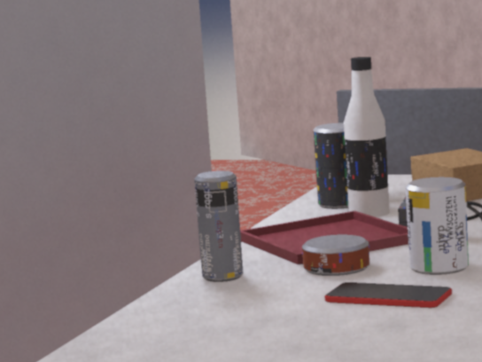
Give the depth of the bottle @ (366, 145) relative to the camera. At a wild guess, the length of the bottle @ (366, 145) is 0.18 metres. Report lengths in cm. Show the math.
Real size ~ 23.1 cm
Opposite edges: (360, 56), (369, 215)
Size in pixels = sqrt((369 - 360)**2 + (215 - 56)**2) = 159 px
Focal length ~ 1550 px
Depth = focal length * real size / size in pixels = 1550 * 23.1 / 159 = 225.2 cm
